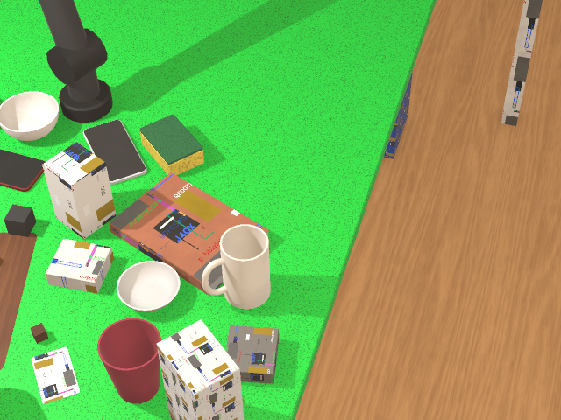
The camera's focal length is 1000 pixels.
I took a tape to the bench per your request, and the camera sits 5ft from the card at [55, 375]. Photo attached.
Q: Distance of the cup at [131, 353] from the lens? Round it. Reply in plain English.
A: Depth: 5ft.
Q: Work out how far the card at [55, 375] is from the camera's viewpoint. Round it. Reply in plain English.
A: 5ft.
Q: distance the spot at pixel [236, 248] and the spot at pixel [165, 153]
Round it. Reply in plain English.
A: It comes to 1ft.
